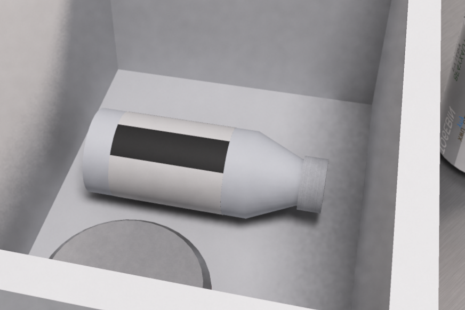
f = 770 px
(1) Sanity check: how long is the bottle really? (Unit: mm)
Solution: roughly 132 mm
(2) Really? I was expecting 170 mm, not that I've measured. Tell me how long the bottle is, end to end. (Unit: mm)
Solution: roughly 132 mm
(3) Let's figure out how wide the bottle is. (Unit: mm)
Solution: roughly 48 mm
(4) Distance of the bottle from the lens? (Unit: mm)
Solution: roughly 412 mm
